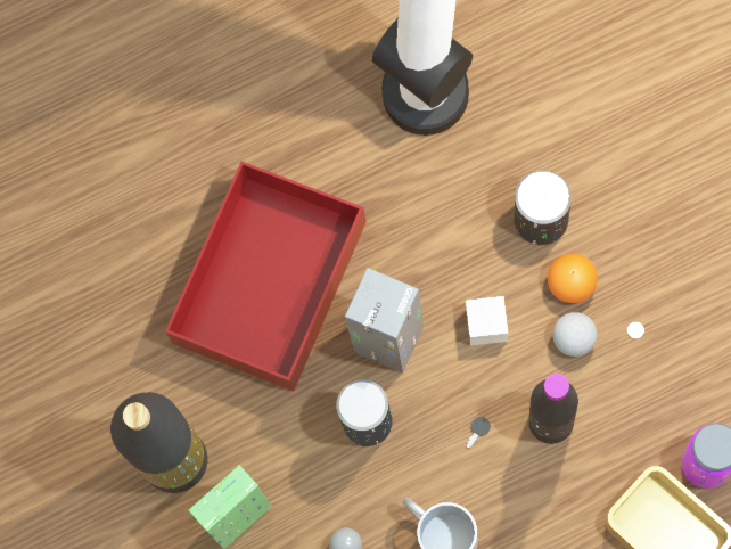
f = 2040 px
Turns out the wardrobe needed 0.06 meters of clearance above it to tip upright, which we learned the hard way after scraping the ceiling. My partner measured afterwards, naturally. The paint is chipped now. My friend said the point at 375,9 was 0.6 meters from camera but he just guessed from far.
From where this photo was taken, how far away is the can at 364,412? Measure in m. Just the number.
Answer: 2.59
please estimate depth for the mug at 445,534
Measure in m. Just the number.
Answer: 2.67
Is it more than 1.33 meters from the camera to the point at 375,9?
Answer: Yes.
